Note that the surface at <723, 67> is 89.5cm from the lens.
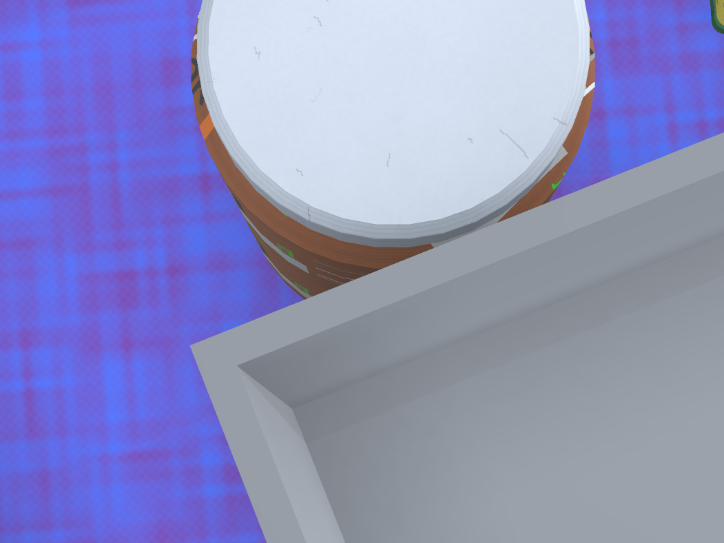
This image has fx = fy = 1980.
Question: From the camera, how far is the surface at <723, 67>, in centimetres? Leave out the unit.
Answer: 89.5

